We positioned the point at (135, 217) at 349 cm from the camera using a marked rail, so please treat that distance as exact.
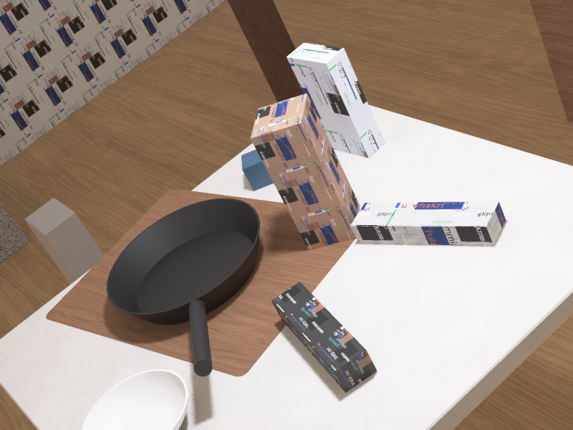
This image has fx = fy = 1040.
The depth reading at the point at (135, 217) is 349 cm.
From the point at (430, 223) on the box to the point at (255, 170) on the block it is 37 cm.
